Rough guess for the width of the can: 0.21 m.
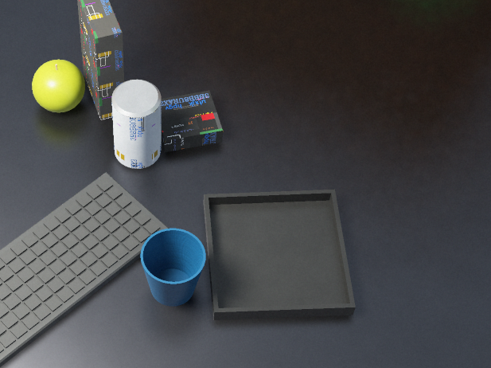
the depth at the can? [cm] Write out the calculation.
True span ~ 6.3 cm
Edges: (113, 124), (160, 124)
Span in the image = 160 - 113 = 47 px
Focal length ~ 1050 px
Distance = focal length * true span / span in the image = 1050 * 6.3 / 47 = 140.7 cm
